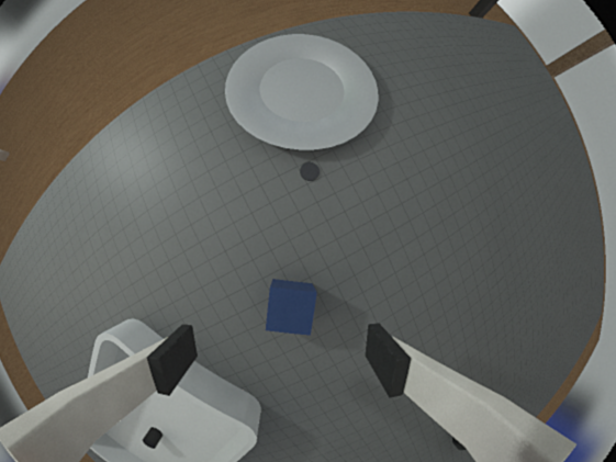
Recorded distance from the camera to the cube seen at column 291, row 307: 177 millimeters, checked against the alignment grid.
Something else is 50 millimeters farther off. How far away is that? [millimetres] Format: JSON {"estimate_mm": 227}
